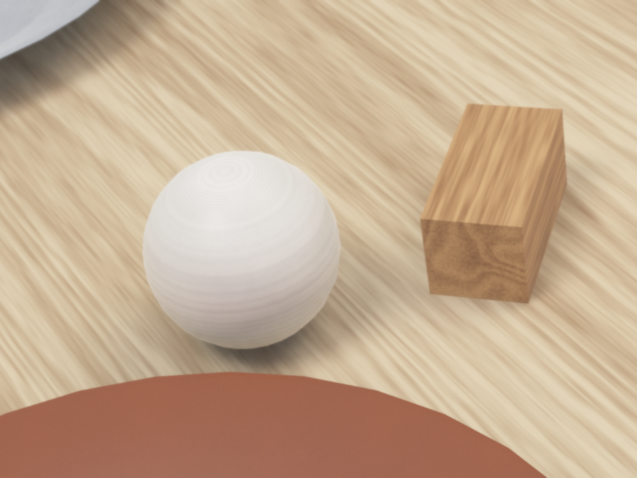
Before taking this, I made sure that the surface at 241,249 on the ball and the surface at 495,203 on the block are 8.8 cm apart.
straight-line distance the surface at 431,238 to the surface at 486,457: 9.6 cm
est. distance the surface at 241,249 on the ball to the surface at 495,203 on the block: 8.8 cm
